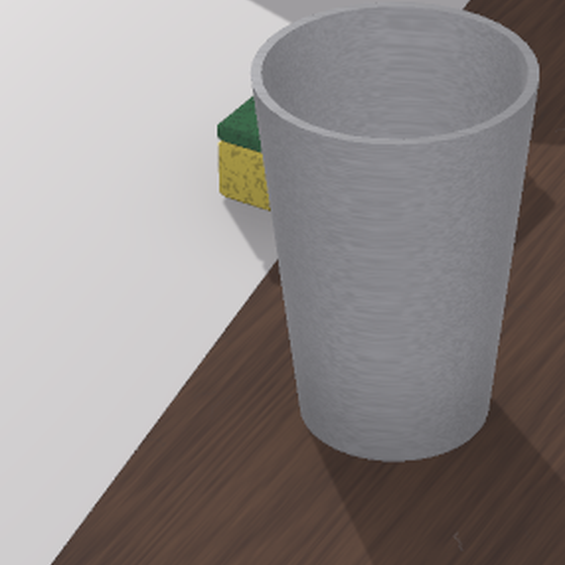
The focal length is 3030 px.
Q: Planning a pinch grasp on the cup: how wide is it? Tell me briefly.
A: Somewhere near 68 mm.
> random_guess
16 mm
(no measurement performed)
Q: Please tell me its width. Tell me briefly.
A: I'd put it at 68 mm.
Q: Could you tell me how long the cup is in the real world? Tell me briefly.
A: Estimated 131 mm.
